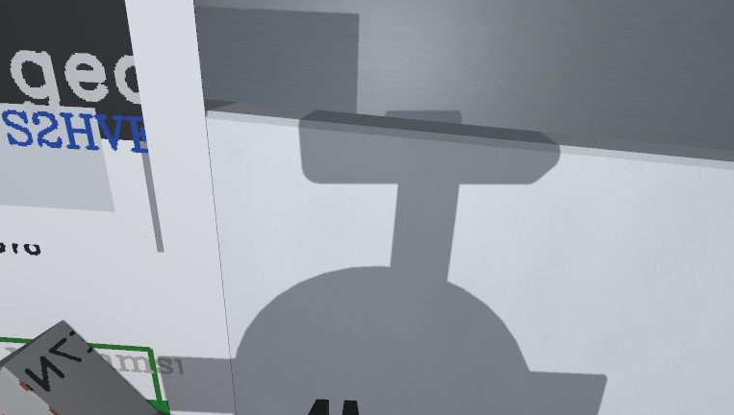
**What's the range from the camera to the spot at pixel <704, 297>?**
12.3 cm, roughly.

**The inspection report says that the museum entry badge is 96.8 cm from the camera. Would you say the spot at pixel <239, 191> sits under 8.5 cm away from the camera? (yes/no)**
No

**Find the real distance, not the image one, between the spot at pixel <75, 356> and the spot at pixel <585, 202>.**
Around 17.8 cm, point to point.

